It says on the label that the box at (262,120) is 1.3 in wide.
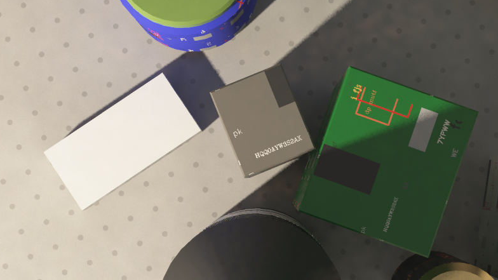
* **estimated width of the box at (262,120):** 1.3 in
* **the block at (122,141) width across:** 1.5 in
